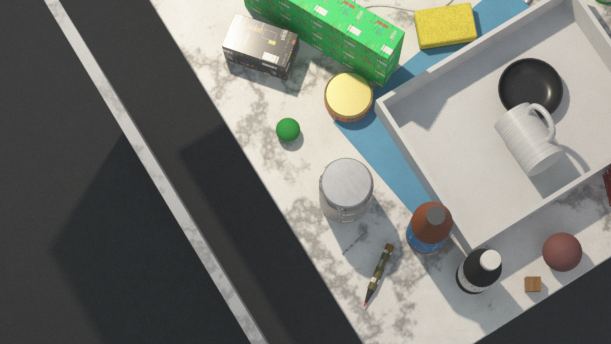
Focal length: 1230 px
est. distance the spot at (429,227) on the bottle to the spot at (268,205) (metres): 0.99
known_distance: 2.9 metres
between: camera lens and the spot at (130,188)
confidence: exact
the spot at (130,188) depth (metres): 2.9
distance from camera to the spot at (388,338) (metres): 2.08
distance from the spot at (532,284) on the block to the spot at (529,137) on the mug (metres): 0.25
